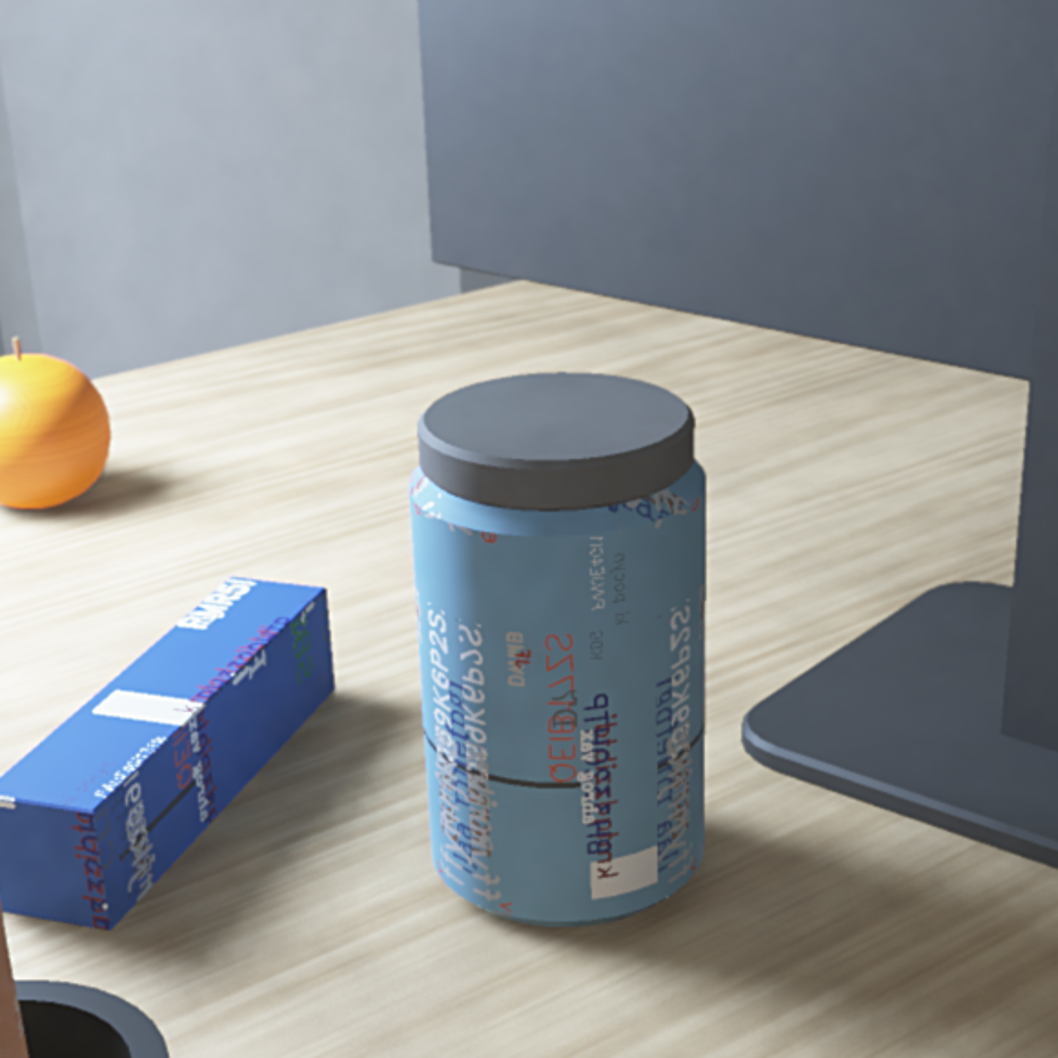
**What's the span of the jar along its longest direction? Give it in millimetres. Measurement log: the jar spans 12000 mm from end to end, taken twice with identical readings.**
12000 mm can't be right. It looks like about 165 mm.

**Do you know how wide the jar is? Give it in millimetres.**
about 84 mm

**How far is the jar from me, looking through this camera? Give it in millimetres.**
about 563 mm

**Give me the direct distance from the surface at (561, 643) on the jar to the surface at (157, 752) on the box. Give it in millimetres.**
about 147 mm

